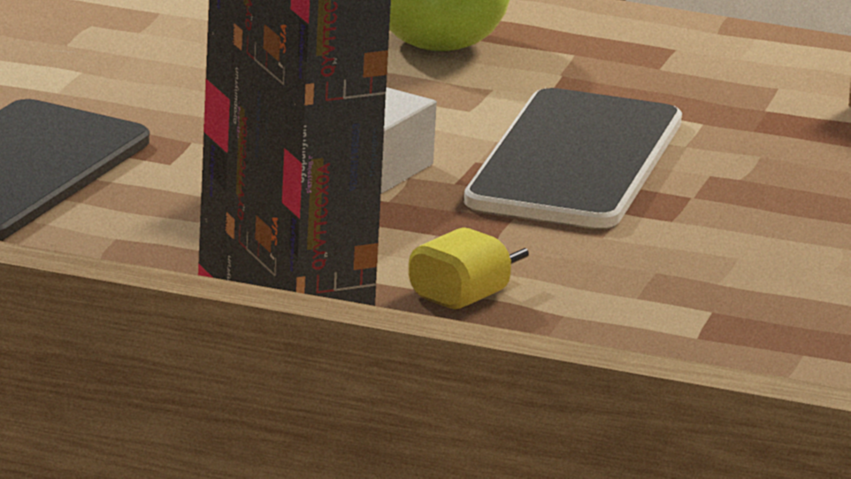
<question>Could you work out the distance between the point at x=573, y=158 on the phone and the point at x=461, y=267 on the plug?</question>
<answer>Approximately 0.18 m</answer>
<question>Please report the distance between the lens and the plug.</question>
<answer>Approximately 2.41 m</answer>
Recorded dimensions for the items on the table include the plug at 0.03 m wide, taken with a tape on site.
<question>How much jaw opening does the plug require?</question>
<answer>0.03 m</answer>
